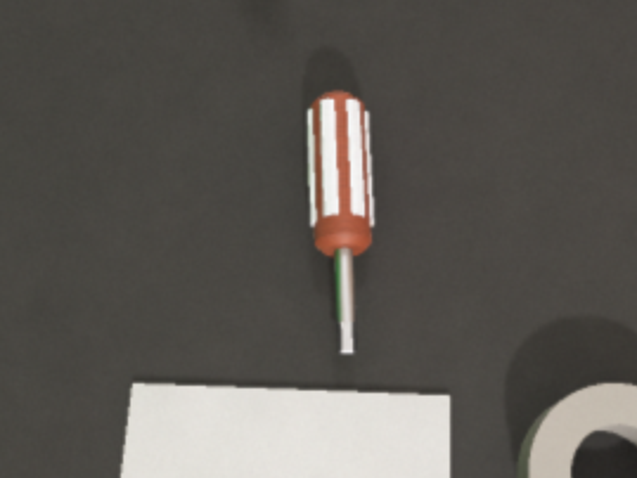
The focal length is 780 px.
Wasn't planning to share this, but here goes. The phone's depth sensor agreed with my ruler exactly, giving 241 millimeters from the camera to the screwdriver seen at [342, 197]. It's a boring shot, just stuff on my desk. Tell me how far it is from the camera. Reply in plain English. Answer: The depth is 241 millimeters.
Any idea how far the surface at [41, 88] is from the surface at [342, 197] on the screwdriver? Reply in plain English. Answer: 117 millimeters
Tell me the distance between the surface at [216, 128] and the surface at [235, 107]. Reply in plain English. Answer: 10 millimeters
